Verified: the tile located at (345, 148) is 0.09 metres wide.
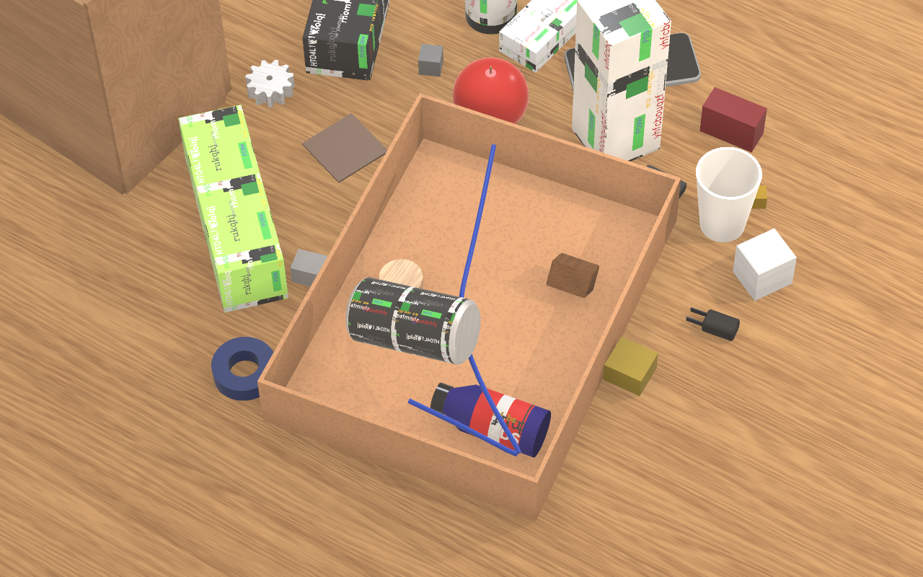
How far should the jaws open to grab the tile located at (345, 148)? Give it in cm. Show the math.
True size = 9.0 cm (from the question)
So the width is 9.0 cm.
